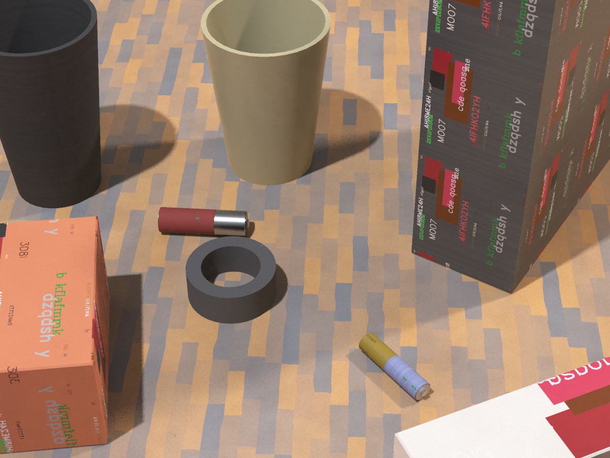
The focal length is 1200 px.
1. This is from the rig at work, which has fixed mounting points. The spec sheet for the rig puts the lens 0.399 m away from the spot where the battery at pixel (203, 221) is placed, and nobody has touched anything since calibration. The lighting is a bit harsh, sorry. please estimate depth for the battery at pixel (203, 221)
0.399 m.
